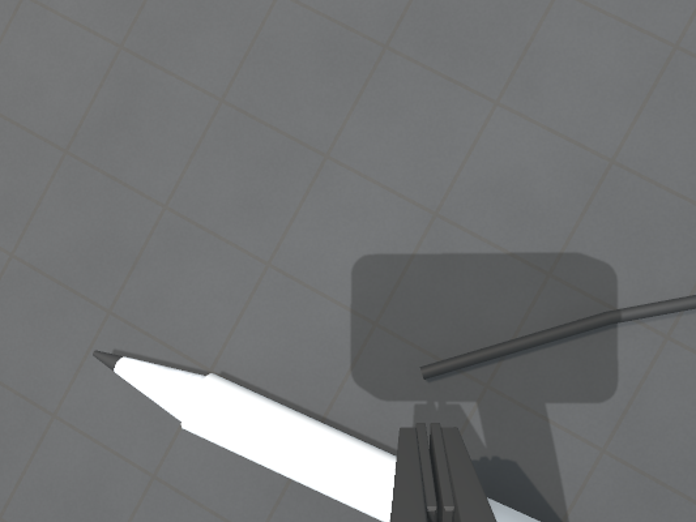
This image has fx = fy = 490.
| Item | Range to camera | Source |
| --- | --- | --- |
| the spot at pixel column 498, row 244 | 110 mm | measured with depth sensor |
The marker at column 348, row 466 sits 100 mm from the camera.
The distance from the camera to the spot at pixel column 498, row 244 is 110 mm.
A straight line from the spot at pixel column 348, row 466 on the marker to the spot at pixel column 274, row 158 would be 70 mm long.
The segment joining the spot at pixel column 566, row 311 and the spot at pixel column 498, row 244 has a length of 21 mm.
